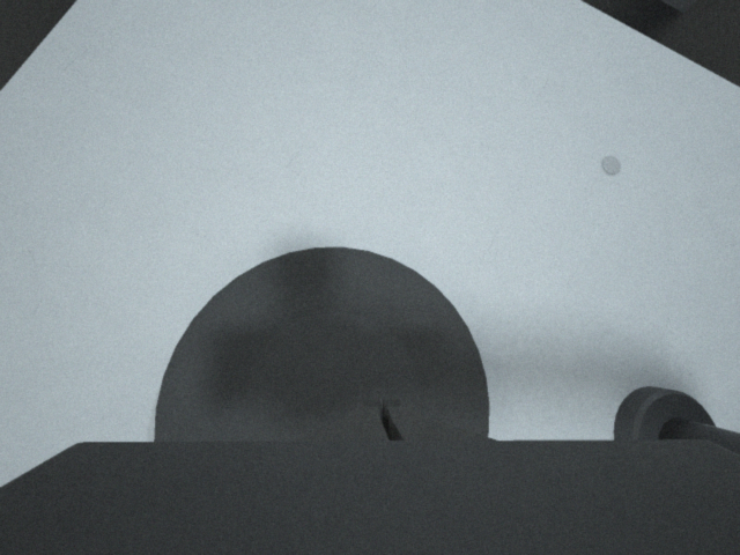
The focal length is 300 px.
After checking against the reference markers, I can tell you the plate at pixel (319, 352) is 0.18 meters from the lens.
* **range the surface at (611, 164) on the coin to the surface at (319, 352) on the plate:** 0.26 meters.
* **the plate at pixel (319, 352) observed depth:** 0.18 meters.
